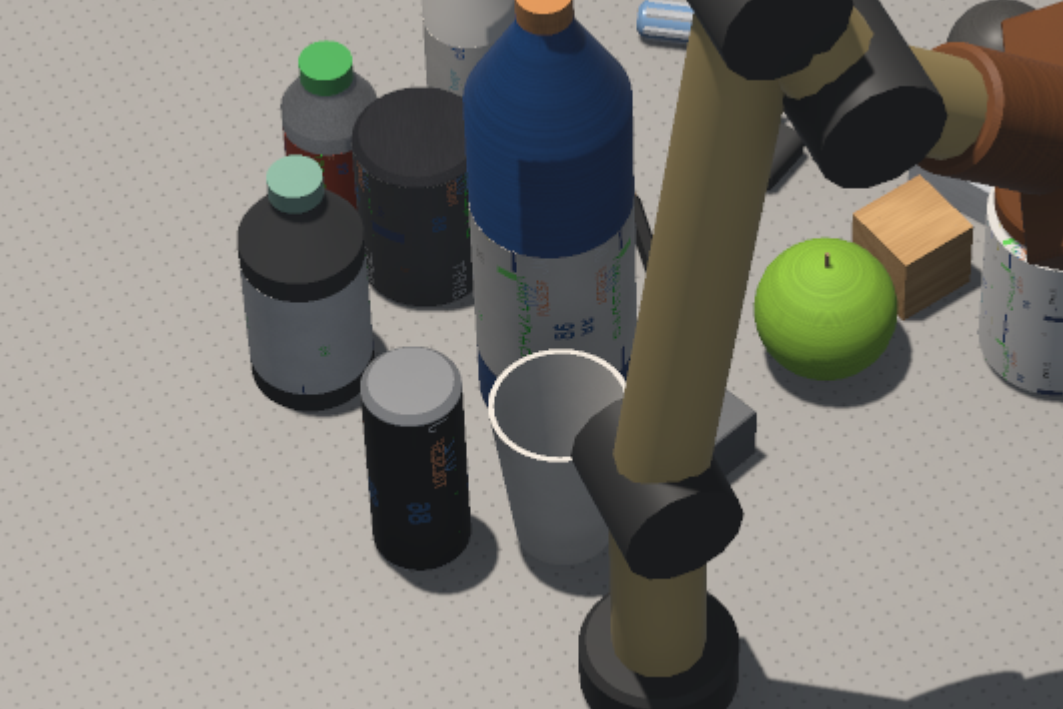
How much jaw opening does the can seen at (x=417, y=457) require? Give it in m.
0.05 meters.
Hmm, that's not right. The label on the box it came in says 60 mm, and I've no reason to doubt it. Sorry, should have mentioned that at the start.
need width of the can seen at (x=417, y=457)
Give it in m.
0.06 meters.
